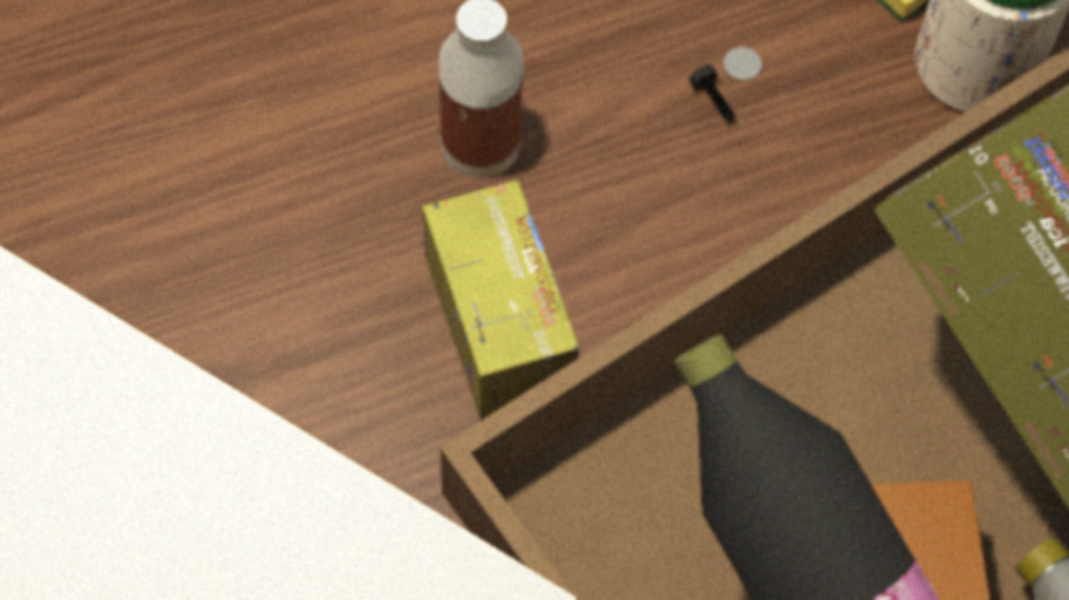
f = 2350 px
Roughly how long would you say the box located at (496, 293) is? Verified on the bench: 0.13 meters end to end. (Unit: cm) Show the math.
Physical size ≈ 13.0 cm (your figure)
So the length is 13.0 cm.
